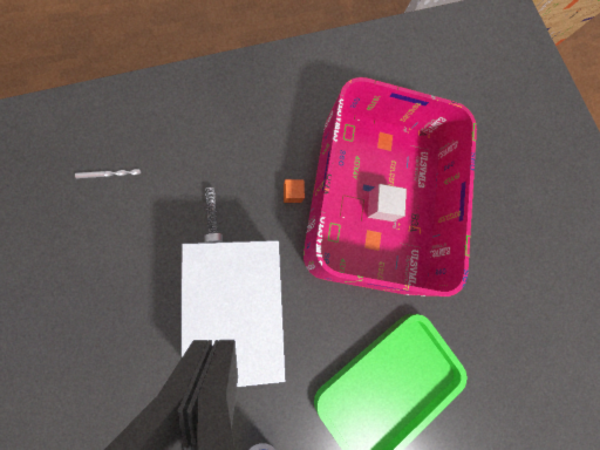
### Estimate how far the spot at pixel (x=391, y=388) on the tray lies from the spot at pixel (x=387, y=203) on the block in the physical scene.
approximately 24.4 cm

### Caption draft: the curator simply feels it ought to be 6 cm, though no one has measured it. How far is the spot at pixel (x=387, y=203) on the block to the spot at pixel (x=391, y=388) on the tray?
approximately 24.4 cm

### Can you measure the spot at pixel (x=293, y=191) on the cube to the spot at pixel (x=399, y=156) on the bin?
approximately 18 cm

